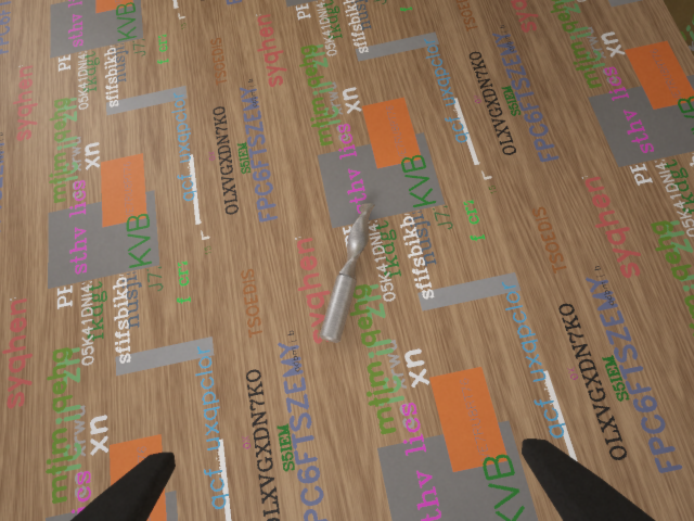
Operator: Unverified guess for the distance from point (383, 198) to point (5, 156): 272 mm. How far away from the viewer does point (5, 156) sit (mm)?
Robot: 314 mm.
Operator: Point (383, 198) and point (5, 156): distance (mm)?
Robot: 269 mm.
